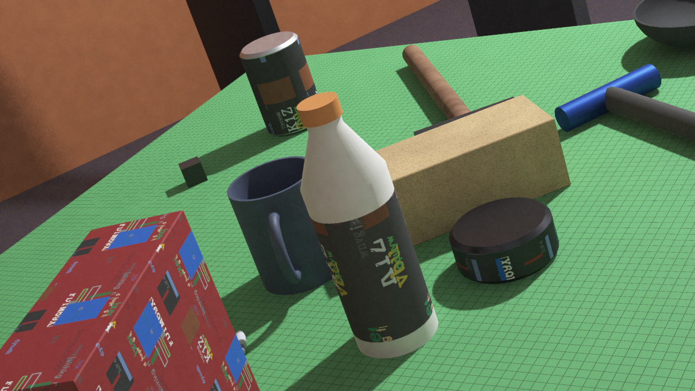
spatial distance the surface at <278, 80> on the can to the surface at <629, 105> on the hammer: 42.8 cm
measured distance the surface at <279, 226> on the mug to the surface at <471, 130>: 20.5 cm
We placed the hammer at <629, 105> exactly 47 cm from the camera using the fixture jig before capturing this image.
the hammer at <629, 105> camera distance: 47 cm
